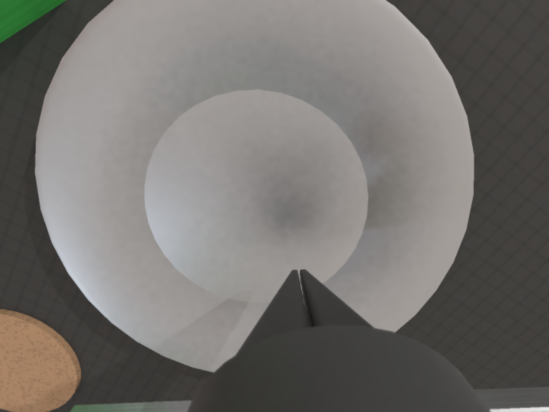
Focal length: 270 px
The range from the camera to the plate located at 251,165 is 14.6 cm.
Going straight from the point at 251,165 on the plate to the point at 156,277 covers 9 cm.
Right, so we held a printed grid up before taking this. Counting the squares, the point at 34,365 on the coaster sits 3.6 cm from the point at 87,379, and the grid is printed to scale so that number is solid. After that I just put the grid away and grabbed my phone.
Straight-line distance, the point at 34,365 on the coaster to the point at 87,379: 3.6 cm.
